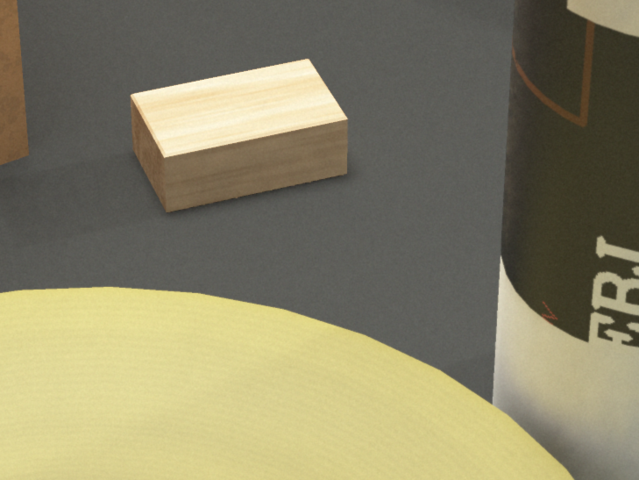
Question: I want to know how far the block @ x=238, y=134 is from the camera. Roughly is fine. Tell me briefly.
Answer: Close to 55 cm.

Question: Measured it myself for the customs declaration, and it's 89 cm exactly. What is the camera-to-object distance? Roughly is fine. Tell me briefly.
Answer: From what you told me, 89 cm.

